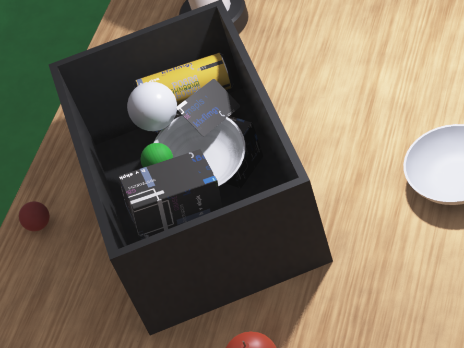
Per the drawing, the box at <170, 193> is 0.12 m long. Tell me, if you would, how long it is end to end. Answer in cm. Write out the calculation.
True span = 12.0 cm, as given
So the length is 12.0 cm.
